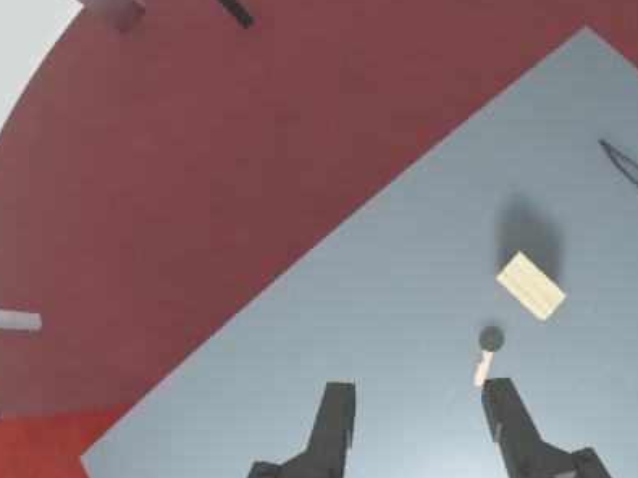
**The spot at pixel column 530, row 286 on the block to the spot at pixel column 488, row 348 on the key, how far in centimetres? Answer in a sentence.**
The straight-line distance between the spot at pixel column 530, row 286 on the block and the spot at pixel column 488, row 348 on the key is 6.9 centimetres.

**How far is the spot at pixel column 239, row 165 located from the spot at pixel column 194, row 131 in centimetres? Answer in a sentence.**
The direct distance between the spot at pixel column 239, row 165 and the spot at pixel column 194, row 131 works out to 39.1 centimetres.

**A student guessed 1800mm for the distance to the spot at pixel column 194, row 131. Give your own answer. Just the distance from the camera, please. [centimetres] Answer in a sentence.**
Seen from the camera, the spot at pixel column 194, row 131 lies at a depth of 180.2 centimetres.

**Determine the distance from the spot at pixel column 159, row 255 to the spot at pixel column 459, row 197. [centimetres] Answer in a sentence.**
Measured in 3D, the distance from the spot at pixel column 159, row 255 to the spot at pixel column 459, row 197 is 169.9 centimetres.

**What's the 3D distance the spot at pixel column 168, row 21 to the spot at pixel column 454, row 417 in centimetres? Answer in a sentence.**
Measured in 3D, the distance from the spot at pixel column 168, row 21 to the spot at pixel column 454, row 417 is 272.8 centimetres.

